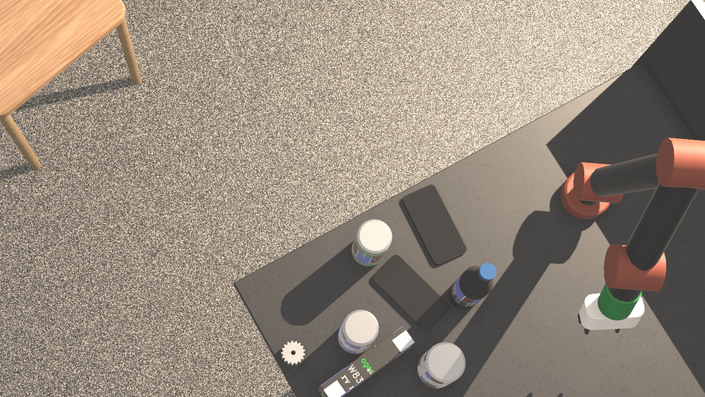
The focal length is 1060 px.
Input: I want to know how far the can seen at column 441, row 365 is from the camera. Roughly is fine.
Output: 1.9 m
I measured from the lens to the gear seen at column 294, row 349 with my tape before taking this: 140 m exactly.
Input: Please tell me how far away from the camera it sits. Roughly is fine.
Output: About 2 m, going by the photo. Is 140 m a typo?
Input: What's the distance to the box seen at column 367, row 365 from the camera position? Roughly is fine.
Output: 1.9 m
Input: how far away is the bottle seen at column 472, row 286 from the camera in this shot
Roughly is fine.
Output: 1.9 m
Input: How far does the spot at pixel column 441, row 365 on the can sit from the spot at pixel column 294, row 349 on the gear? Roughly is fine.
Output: 0.3 m
